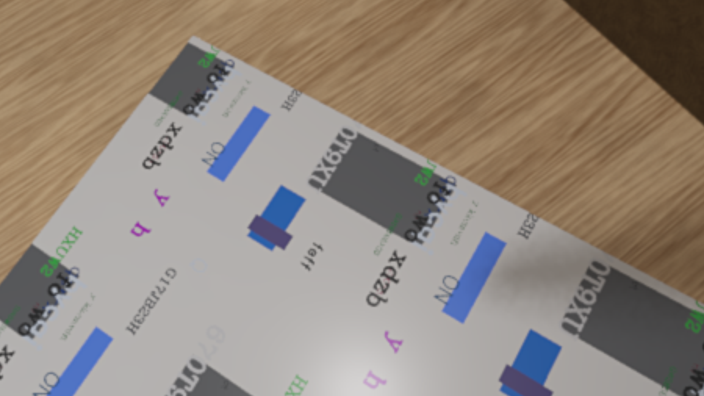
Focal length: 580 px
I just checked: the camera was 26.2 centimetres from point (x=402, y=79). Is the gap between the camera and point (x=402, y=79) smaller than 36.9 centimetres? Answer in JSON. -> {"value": true}
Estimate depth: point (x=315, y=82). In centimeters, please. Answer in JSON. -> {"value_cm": 26.3}
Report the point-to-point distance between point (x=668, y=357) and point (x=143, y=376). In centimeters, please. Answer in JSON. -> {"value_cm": 19.8}
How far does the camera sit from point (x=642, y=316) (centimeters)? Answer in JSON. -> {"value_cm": 22.7}
